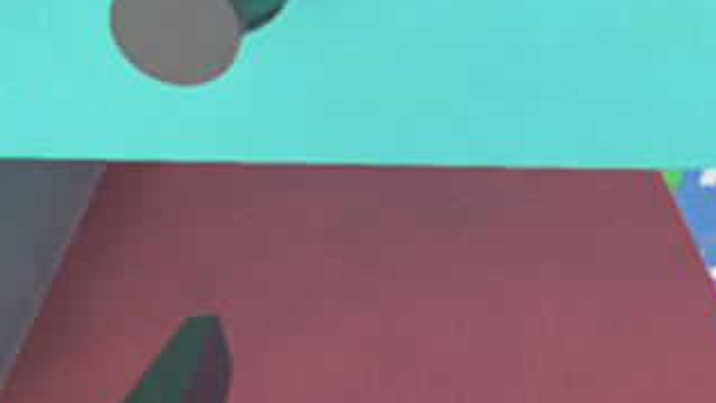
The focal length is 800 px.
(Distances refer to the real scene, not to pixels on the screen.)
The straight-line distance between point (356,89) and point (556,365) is 28.6 centimeters.
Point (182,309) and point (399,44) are 32.5 centimeters apart.
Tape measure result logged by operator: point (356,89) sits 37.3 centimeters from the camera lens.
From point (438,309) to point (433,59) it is 28.2 centimeters.
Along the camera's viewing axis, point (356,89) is 37.3 centimeters out.
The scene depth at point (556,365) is 55.5 centimeters.
